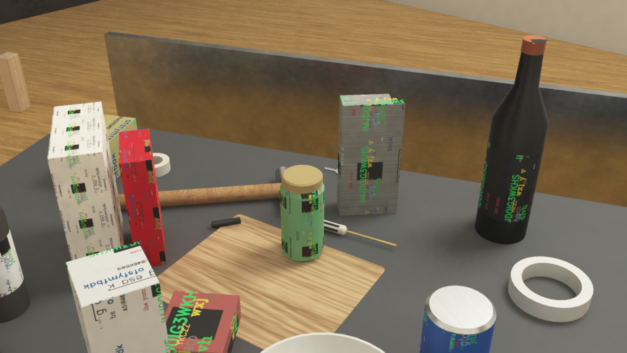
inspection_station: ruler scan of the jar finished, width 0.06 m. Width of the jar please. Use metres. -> 0.06
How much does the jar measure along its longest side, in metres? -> 0.14
